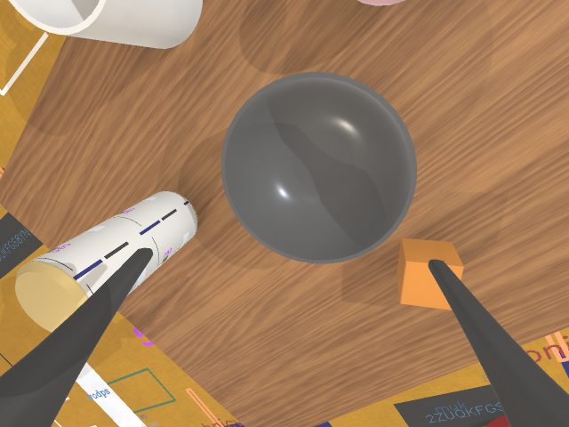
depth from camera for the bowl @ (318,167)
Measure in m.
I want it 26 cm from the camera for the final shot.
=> 0.246 m
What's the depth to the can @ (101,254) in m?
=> 0.196 m
